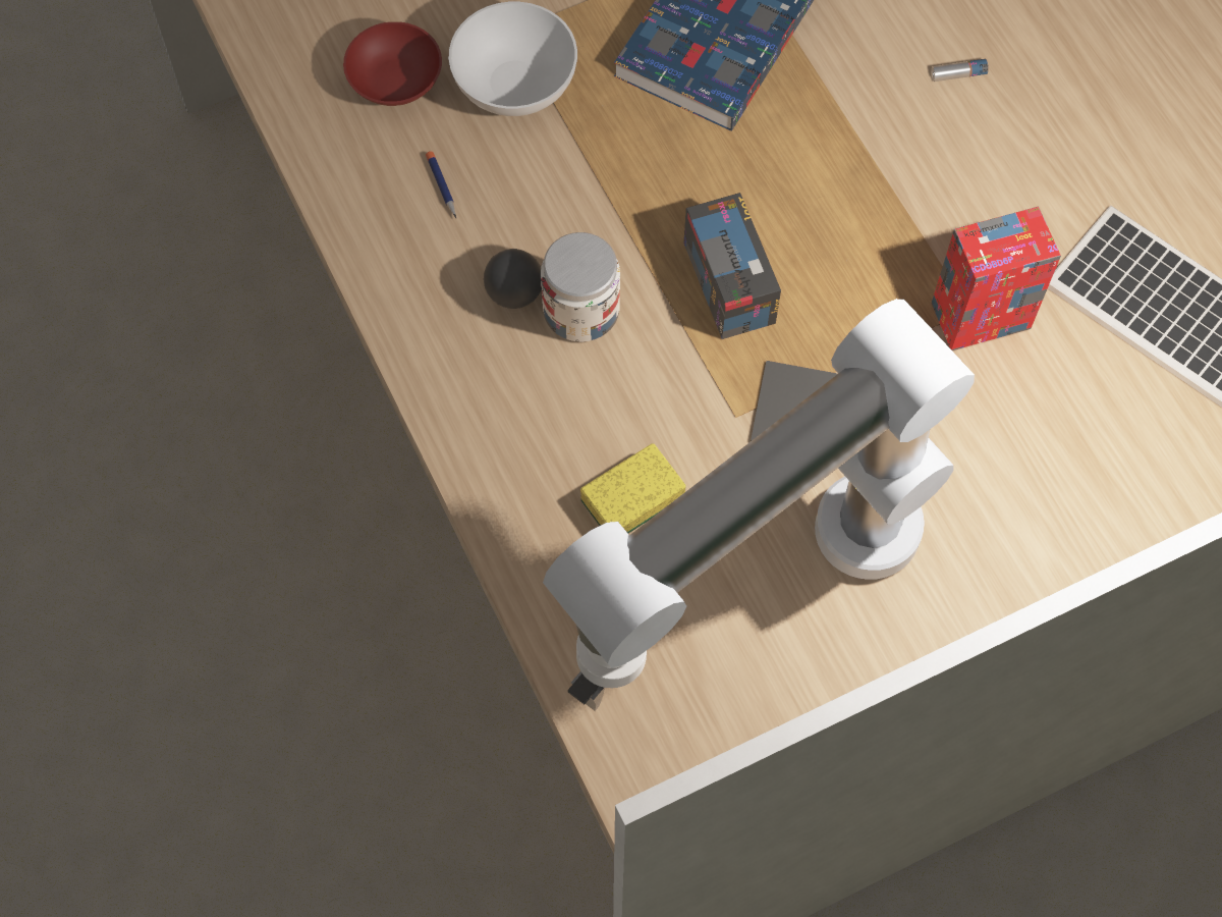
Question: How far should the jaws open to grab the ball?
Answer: 0.06 metres

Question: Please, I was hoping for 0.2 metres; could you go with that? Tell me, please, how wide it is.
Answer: 0.06 metres

